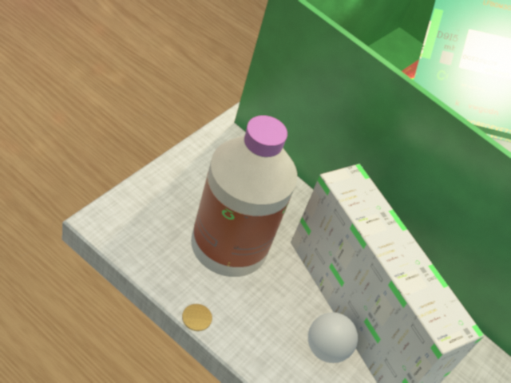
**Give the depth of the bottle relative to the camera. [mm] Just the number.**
548

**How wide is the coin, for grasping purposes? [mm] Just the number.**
24

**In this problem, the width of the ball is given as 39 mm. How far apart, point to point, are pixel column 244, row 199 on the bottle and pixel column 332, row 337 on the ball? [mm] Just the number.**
129

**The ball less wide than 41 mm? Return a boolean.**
True

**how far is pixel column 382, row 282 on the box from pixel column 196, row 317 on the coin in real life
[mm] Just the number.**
153

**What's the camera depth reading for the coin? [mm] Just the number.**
597

